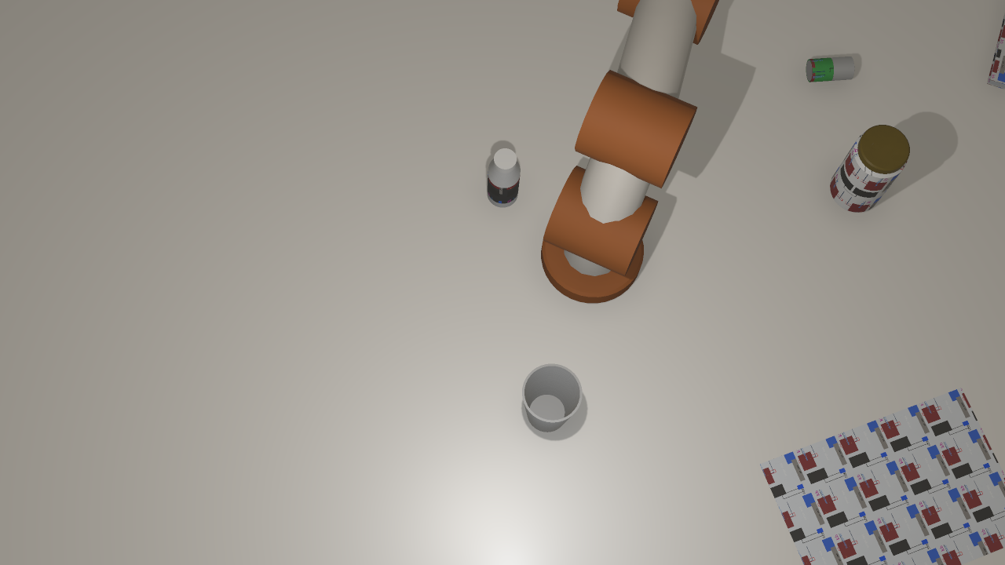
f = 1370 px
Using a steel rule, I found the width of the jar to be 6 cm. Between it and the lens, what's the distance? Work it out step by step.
Physical size = 6.0 cm (your figure)
Endpoints: (848, 154), (892, 183)
Size in the image = √((892 - 848)² + (183 - 154)²) = 53 px
Depth = focal length · physical size / size in the image = 1370 · 6.0 / 53 = 155.1 cm
